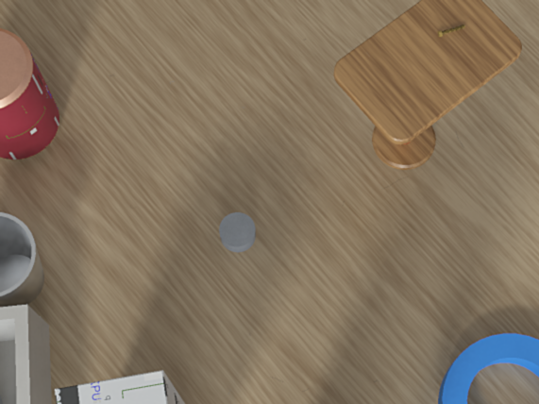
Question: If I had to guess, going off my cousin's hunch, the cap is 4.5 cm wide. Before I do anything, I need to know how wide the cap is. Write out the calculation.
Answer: Distance ≈ 84.5 cm
Endpoints: (219, 232), (255, 232)
Span in pixels = 255 − 219 = 36 px
Focal length ≈ 1000 px
Physical span = distance × span in pixels ÷ focal length = 84.5 × 36 ÷ 1000 = 3.0 cm
